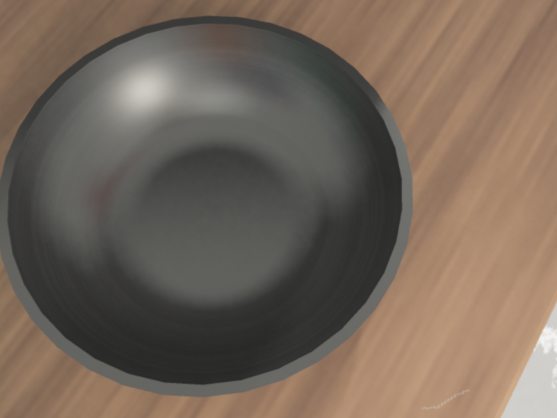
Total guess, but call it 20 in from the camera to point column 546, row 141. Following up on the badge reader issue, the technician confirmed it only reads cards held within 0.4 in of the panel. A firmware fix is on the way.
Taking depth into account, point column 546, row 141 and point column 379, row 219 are 2.9 in apart.
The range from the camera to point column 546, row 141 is 8.9 in.
